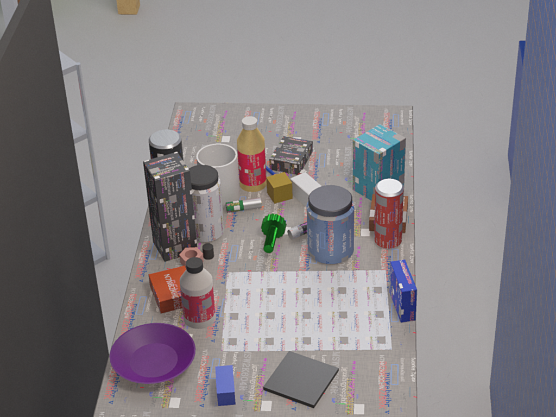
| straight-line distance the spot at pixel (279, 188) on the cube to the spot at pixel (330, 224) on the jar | 0.2 m |
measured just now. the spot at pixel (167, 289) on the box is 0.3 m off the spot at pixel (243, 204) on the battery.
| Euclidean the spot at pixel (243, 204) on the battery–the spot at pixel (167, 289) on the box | 0.3 m |
